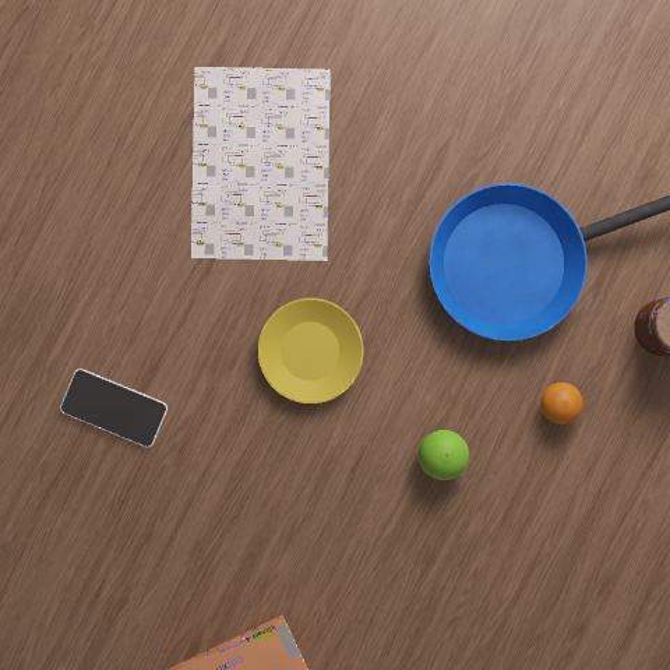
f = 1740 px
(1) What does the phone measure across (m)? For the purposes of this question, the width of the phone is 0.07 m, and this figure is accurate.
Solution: 0.07 m
